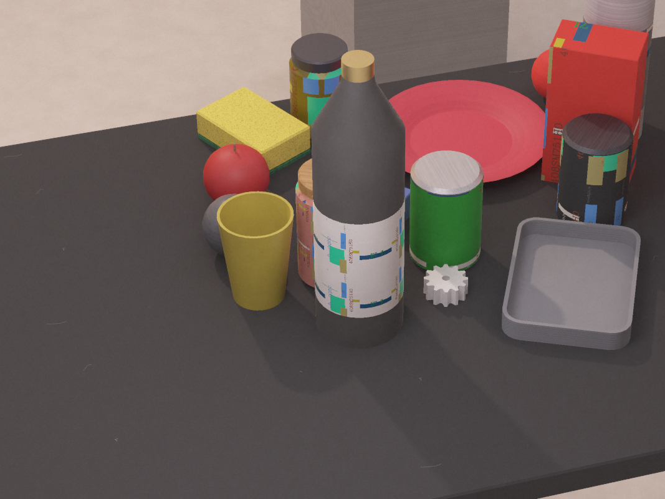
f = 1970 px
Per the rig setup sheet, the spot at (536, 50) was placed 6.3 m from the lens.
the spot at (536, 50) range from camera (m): 6.3
